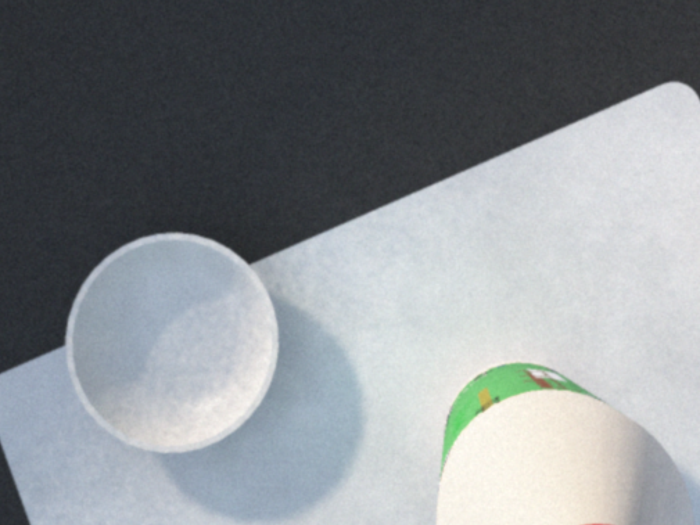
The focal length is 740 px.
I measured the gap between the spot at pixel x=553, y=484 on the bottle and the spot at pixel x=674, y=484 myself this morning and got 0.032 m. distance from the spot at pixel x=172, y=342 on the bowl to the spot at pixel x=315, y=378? 0.057 m
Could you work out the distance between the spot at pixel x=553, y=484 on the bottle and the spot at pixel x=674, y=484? 0.032 m
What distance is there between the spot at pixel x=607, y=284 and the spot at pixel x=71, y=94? 0.224 m
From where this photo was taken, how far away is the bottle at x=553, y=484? 0.134 m
